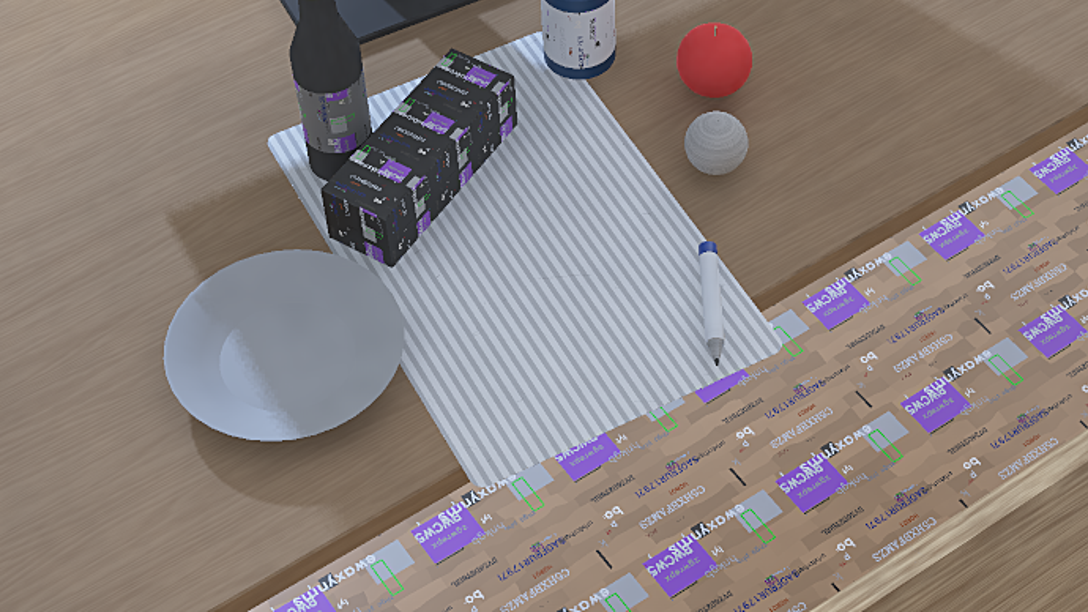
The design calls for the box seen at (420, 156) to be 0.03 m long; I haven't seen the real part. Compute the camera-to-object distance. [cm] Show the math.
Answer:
Physical size: about 21.0 cm
Endpoints: (343, 244), (496, 68)
Size in the image = sqrt((496 - 343)^2 + (244 - 68)^2) = 233 px
Focal length: about 2120 px
Distance = focal length * physical size / size in the image = 2120 * 21.0 / 233 = 191.1 cm
